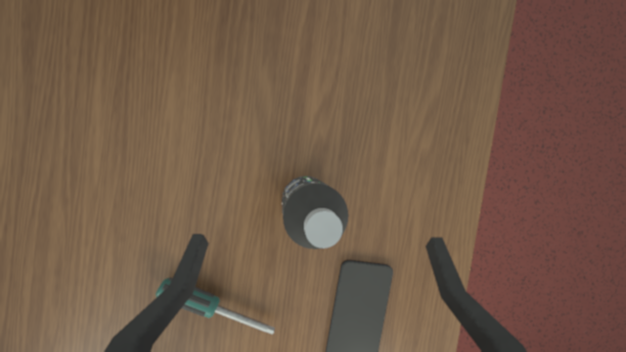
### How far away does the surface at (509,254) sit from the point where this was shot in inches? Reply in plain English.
It's 55.6 in away.

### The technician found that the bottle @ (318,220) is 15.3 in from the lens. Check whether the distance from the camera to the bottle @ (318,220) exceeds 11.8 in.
Yep

